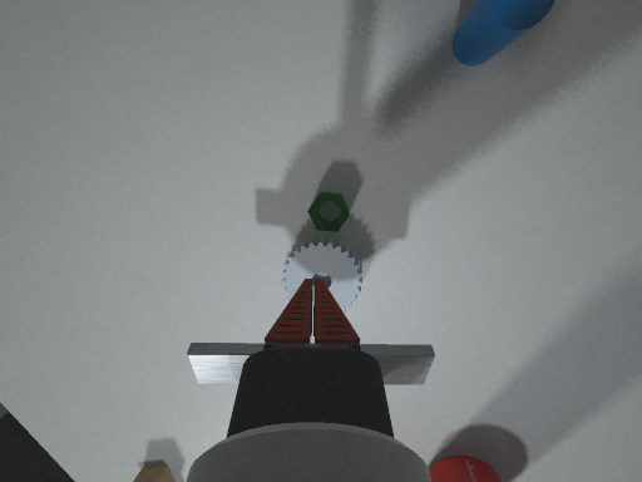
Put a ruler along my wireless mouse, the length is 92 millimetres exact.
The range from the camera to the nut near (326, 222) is 210 millimetres.
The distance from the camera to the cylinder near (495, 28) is 134 millimetres.
